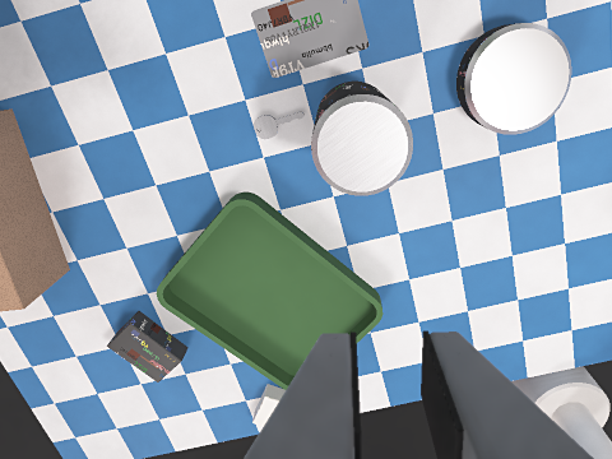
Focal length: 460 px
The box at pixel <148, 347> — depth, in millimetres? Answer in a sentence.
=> The z-distance from the camera to the box at pixel <148, 347> is 477 mm.
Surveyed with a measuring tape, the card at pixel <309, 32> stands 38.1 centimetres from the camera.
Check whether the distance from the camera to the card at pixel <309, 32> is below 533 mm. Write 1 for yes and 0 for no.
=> 1
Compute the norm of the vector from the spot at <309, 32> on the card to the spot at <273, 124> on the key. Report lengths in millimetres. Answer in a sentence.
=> As the crow flies, the spot at <309, 32> on the card to the spot at <273, 124> on the key is 81 mm.
